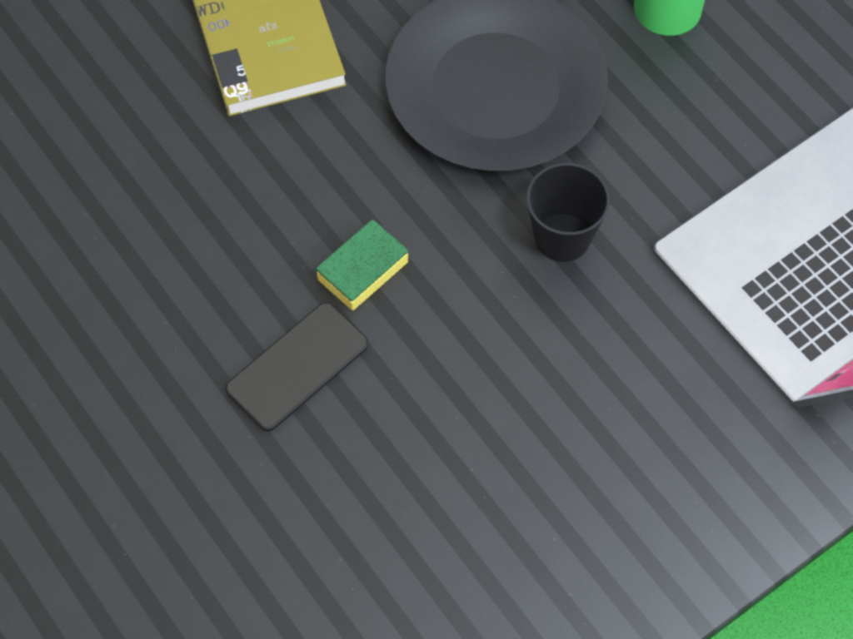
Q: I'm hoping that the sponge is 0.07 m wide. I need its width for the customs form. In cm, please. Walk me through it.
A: Distance from the camera ≈ 183.9 cm
Edge pixels: (344, 243), (380, 285)
Apparent size = √((380 − 344)² + (285 − 243)²) = 55 px
Focal length ≈ 1700 px
Real size = distance from the camera × apparent size ÷ focal length = 183.9 × 55 ÷ 1700 = 5.9 cm
